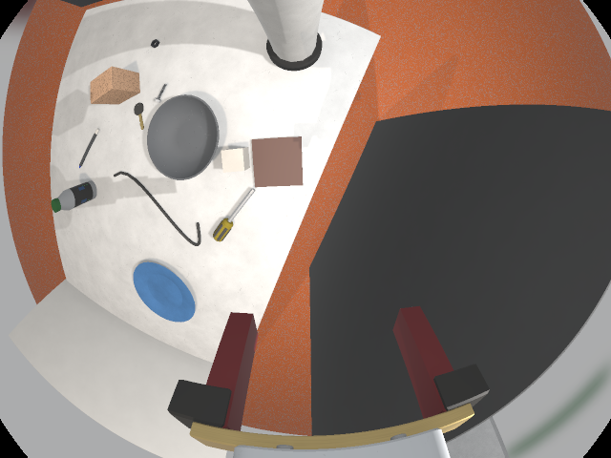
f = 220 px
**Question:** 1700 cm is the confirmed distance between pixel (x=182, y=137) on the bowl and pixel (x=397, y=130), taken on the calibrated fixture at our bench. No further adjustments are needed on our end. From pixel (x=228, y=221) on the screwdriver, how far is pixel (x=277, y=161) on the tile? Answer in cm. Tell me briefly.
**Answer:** approx 14 cm

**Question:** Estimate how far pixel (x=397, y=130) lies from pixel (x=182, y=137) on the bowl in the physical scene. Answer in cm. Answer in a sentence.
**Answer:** About 75 cm, going by the photo. Is 1700 cm a typo?

